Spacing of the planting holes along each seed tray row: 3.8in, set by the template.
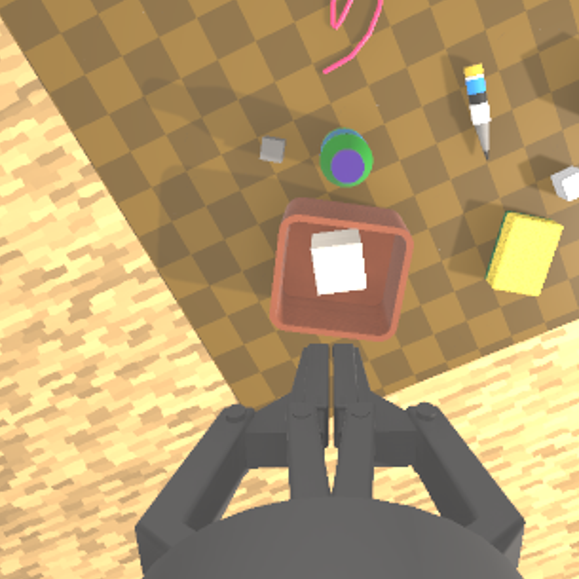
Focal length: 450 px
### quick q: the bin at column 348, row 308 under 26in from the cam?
Yes

